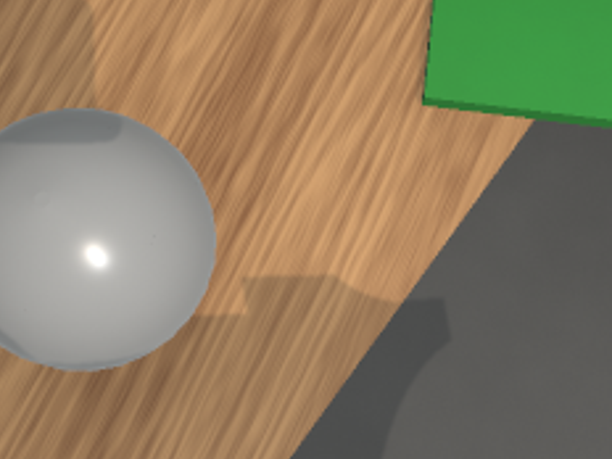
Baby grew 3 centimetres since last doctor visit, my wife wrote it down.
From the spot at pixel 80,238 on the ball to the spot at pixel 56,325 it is 2 centimetres.
